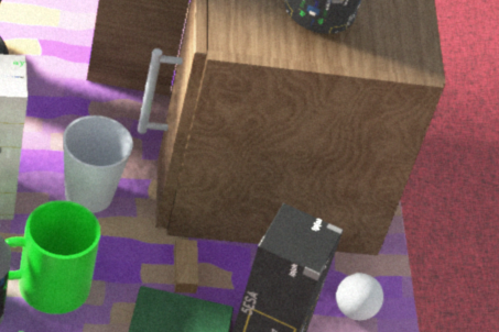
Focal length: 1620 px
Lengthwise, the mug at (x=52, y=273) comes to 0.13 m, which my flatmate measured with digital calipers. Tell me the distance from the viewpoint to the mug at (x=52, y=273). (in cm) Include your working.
Real size = 13.0 cm, as given
Edges: (39, 310), (59, 200)
Size in the image = sqrt((59 - 39)**2 + (310 - 200)**2) = 112 px
Depth = focal length * real size / size in the image = 1620 * 13.0 / 112 = 188.0 cm
